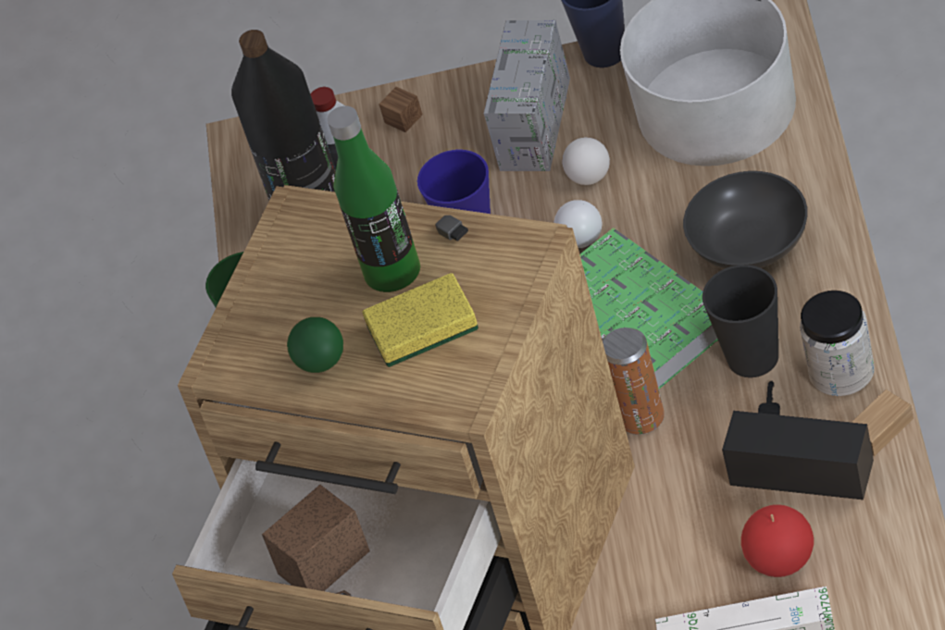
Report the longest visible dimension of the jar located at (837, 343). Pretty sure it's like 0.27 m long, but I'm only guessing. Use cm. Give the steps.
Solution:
Depth ≈ 381.3 cm
Edges: (826, 290), (846, 394)
Size in the image = √((846 - 826)² + (394 - 290)²) = 106 px
Focal length ≈ 3430 px
Physical size = depth · size in the image / focal length = 381.3 · 106 / 3430 = 11.8 cm
